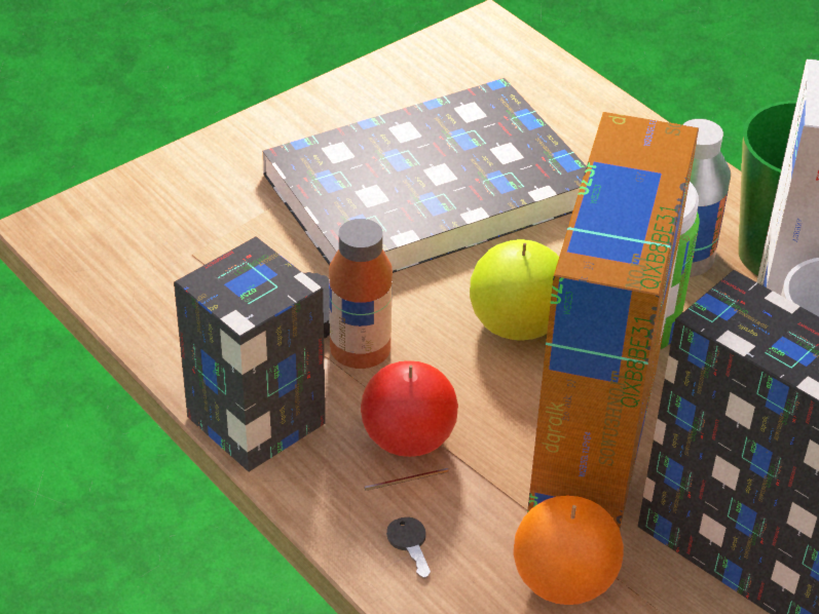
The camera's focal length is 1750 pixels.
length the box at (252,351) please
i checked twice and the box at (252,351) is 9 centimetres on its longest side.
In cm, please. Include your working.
Physical size = 9.0 cm (your figure)
So the length is 9.0 cm.
